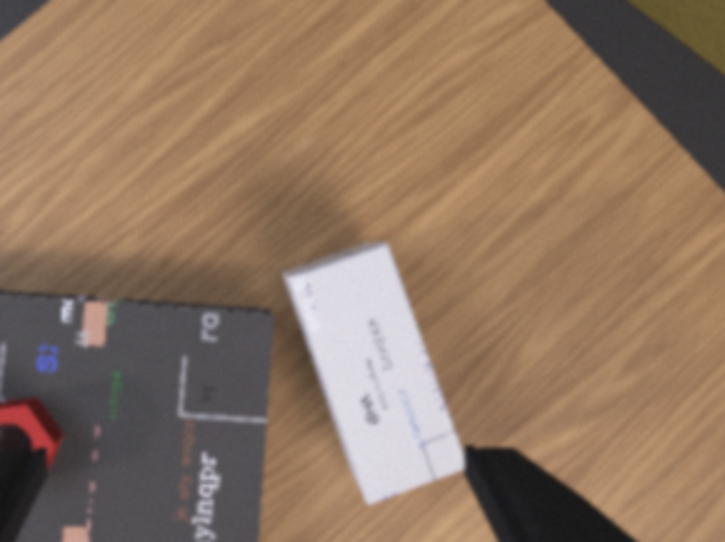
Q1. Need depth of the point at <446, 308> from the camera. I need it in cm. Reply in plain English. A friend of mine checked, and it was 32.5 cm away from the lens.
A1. 32.5 cm from the camera.

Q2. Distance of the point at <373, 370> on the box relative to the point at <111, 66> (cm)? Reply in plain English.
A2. I get 16.2 cm.

